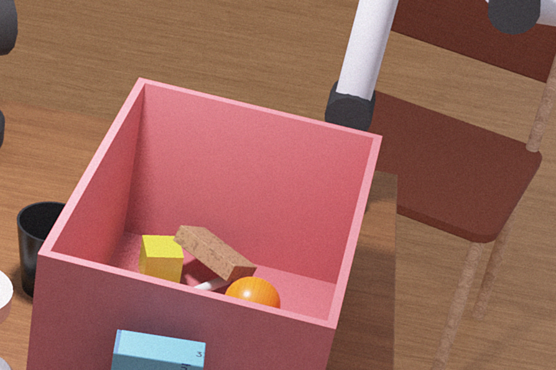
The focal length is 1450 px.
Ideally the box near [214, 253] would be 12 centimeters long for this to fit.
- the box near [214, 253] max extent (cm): 10
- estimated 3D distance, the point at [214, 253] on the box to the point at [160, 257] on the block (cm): 6
